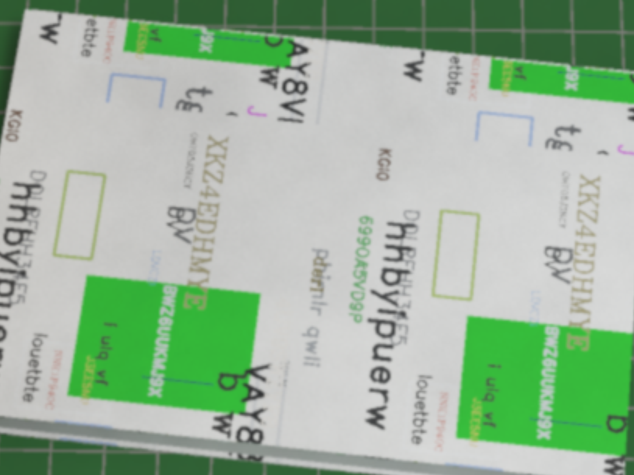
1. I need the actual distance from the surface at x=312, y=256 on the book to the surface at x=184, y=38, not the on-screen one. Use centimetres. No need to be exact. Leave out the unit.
8
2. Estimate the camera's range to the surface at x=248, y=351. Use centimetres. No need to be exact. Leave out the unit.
67
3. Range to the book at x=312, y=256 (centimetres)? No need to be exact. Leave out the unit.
68
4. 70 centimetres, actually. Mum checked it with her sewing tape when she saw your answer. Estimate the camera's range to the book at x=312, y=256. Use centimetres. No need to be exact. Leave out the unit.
70
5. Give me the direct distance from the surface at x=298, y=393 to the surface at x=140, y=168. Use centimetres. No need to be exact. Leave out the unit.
9
